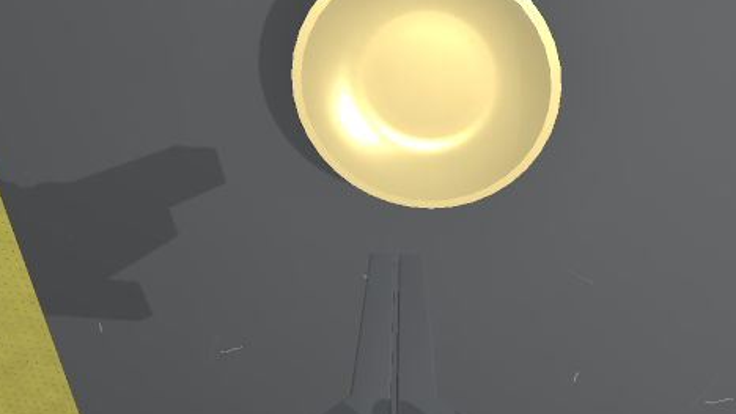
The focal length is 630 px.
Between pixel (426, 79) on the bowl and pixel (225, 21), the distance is 71 millimeters.
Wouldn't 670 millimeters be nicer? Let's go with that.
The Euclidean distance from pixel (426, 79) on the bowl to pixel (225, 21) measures 71 millimeters.
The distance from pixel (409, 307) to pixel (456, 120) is 99 millimeters.
